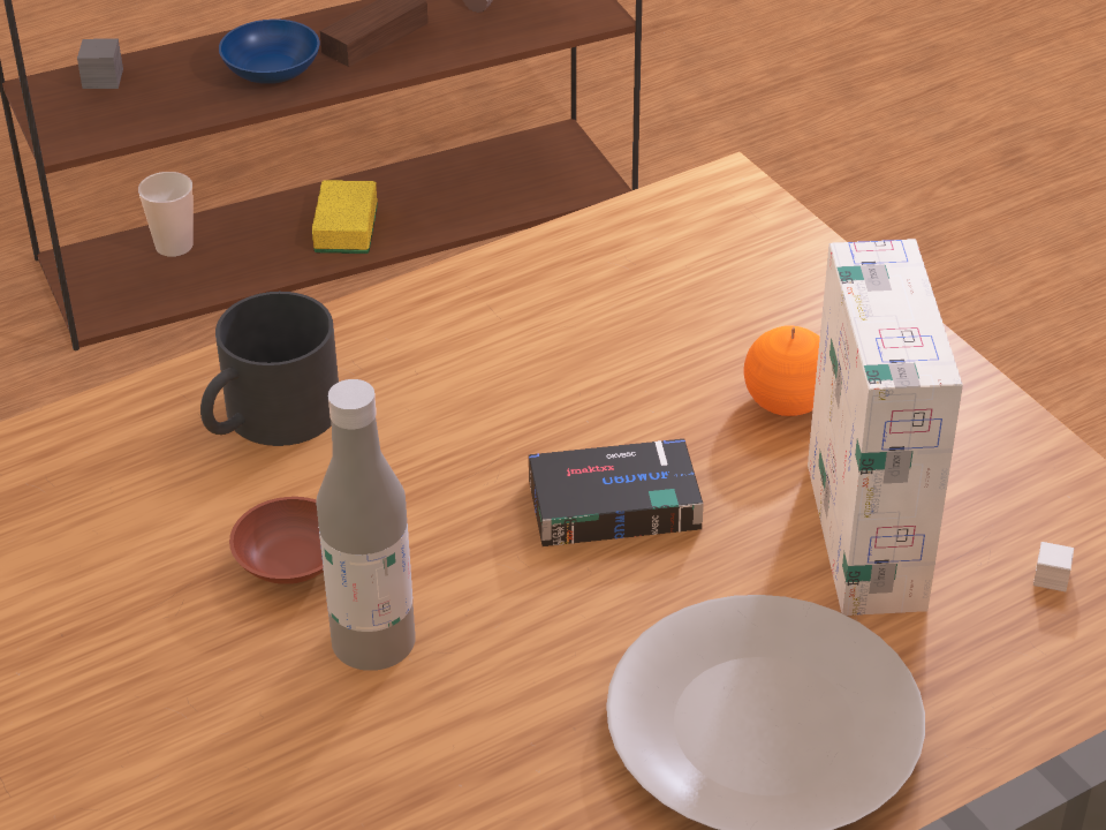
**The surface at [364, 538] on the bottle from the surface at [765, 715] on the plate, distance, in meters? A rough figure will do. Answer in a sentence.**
The distance is about 0.3 m.

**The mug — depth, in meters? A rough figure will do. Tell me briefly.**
Close to 1.7 m.

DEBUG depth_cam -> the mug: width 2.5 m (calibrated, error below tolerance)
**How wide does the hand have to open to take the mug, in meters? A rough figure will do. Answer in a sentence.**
I think there's been a mix-up: it looks like 0.1 m, not 2.5 m.

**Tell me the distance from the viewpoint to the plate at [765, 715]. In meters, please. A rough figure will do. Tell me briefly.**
Depth: 1.5 m.

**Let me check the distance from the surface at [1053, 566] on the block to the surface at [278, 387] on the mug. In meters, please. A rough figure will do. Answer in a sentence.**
I get 0.6 m.

